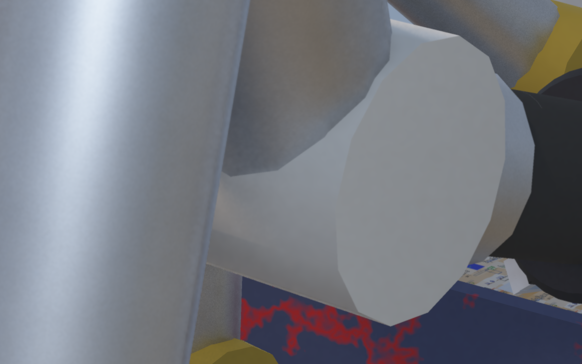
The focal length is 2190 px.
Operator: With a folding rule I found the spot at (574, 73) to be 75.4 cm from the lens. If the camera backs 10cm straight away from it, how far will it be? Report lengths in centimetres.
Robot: 85.4cm.
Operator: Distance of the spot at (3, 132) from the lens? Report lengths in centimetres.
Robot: 46.6cm.
